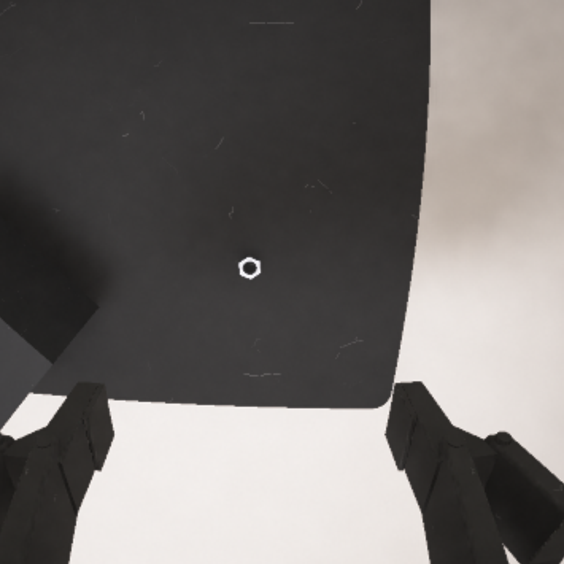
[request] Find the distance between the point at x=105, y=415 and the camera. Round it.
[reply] around 0.13 m
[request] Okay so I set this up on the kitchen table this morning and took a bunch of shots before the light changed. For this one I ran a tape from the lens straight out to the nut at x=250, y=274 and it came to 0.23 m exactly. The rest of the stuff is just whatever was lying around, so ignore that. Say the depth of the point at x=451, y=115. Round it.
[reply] around 0.21 m
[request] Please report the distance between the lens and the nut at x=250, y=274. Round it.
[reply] 0.23 m
